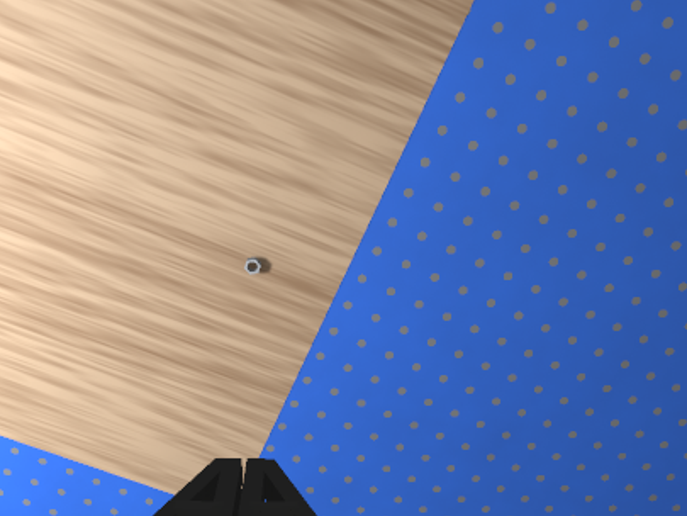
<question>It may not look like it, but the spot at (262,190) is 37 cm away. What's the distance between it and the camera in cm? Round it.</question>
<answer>37 cm</answer>
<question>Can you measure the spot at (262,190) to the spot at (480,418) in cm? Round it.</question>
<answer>roughly 22 cm</answer>
